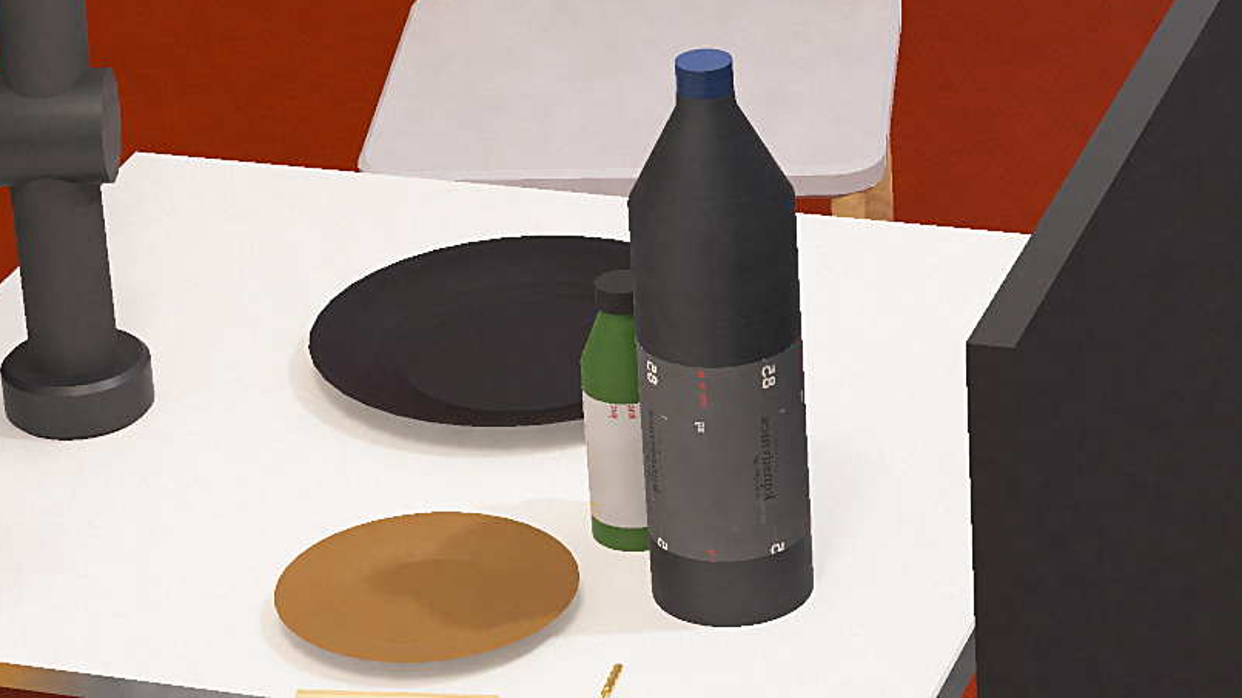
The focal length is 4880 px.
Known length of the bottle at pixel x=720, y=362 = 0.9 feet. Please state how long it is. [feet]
0.9
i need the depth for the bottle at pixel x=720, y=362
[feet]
7.2
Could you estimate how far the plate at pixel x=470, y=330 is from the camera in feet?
8.3
